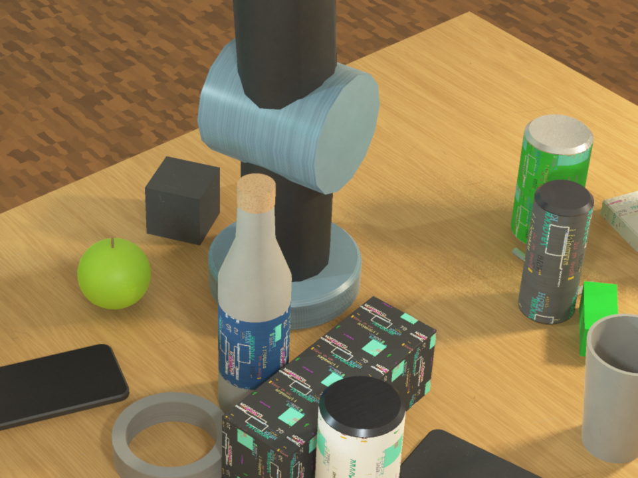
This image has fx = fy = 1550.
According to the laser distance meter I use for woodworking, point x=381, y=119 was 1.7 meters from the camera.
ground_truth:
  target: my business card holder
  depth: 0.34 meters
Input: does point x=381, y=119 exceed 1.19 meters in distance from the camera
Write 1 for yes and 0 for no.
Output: 1
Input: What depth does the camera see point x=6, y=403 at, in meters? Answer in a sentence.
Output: Along the camera's viewing axis, point x=6, y=403 is 1.32 meters out.
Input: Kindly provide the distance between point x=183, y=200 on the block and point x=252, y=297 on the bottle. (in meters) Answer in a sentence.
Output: The vector from point x=183, y=200 on the block to point x=252, y=297 on the bottle has a length of 0.27 meters.
